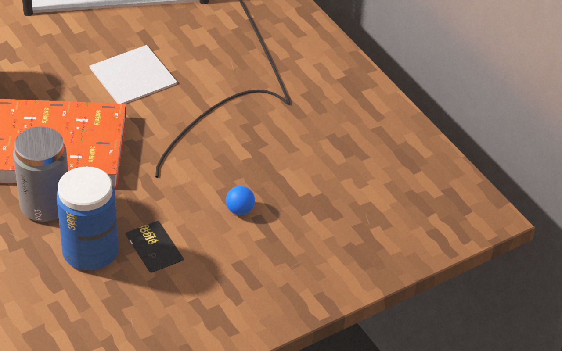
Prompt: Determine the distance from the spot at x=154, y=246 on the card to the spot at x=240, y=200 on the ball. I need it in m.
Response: 0.14

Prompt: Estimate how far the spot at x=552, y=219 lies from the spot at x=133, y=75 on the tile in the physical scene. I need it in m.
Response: 0.7

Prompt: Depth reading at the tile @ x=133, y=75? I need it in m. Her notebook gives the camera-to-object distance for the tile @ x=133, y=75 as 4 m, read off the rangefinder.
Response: 4

